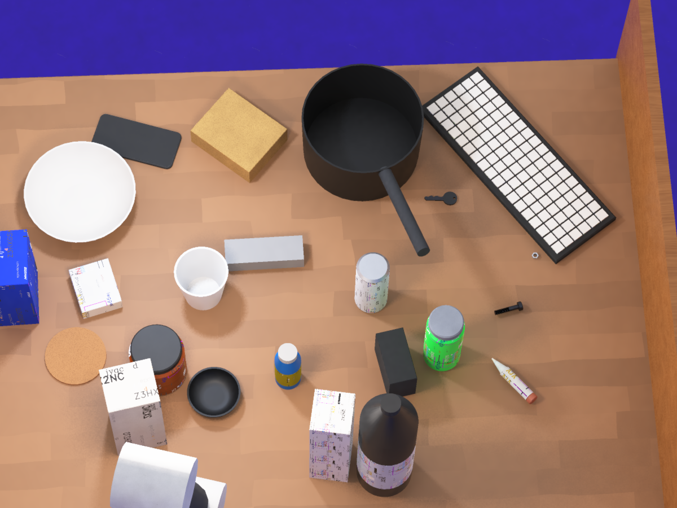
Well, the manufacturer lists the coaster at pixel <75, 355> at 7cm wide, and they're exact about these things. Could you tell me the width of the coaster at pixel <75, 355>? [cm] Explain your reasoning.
True span: about 7.0 cm, as given
Answer: 7.0 cm
